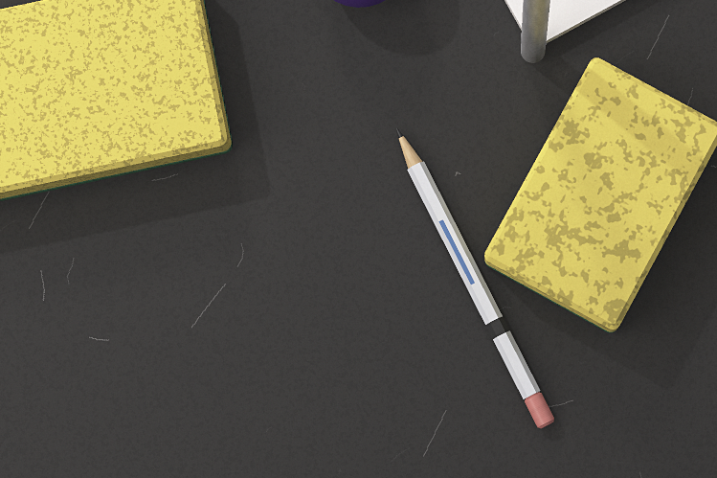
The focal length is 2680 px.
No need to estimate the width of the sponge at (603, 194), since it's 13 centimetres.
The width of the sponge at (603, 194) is 13 centimetres.
